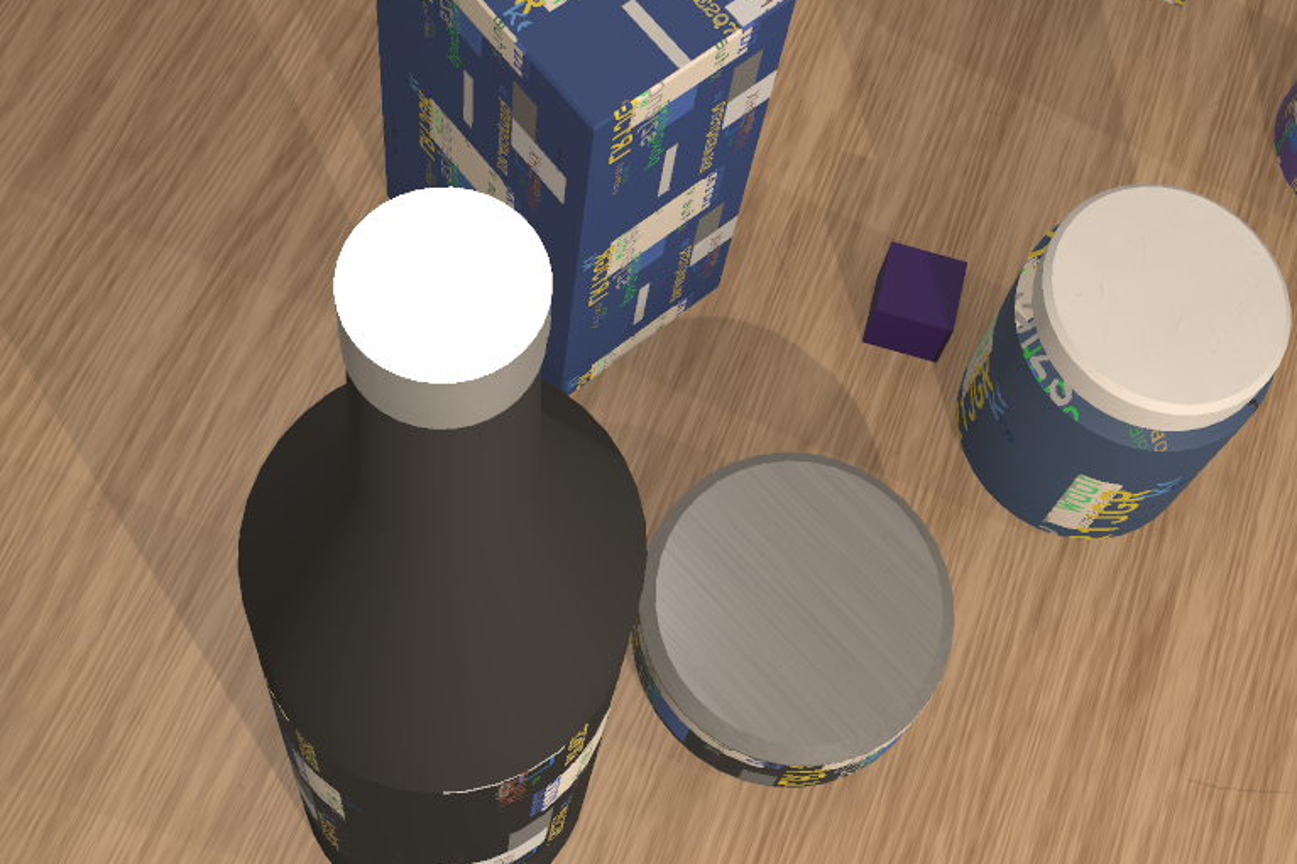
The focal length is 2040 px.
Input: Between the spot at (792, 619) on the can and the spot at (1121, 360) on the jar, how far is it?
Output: I'd say 0.111 metres.
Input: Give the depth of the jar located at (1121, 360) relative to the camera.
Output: It's about 0.516 metres away.
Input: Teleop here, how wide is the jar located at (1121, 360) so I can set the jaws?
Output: 0.068 metres
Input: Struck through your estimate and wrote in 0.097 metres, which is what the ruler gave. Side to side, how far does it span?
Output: 0.097 metres wide.
